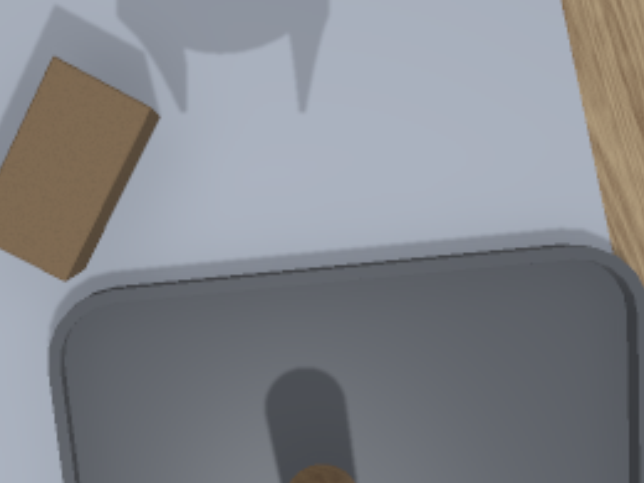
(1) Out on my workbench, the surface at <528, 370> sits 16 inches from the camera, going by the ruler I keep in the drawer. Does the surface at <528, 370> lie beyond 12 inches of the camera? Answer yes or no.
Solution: yes
